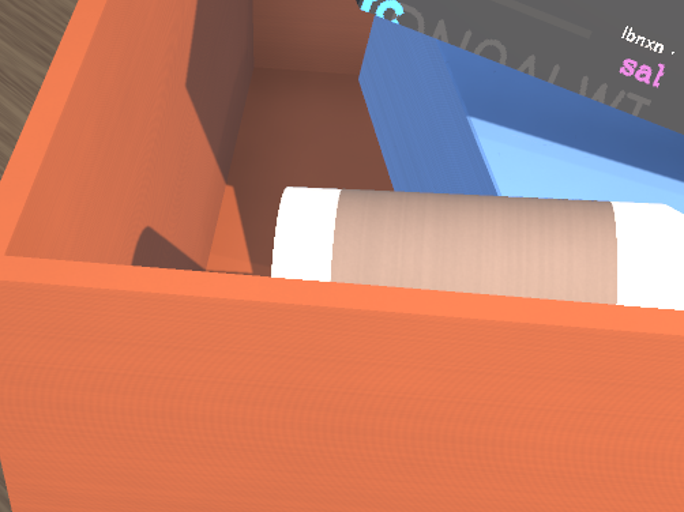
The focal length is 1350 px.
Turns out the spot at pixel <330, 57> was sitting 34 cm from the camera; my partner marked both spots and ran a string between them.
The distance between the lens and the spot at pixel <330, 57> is 34 cm.
